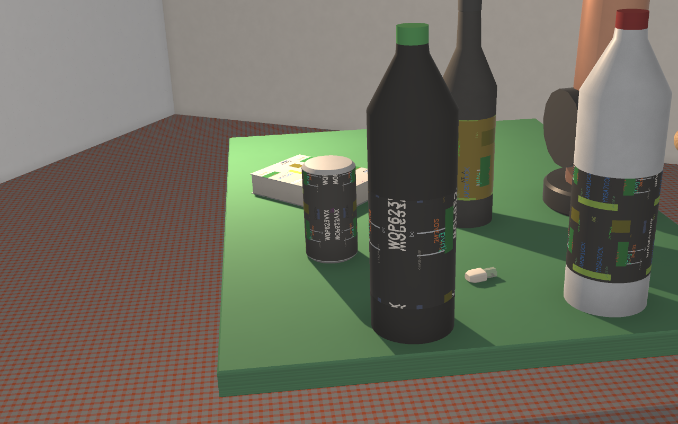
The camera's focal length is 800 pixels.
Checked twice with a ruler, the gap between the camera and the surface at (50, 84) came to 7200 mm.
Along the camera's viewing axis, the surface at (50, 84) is 7200 mm out.
